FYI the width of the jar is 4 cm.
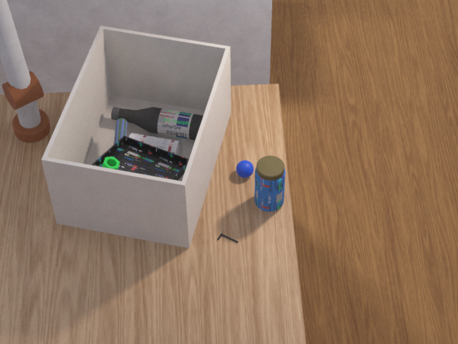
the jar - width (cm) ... 4
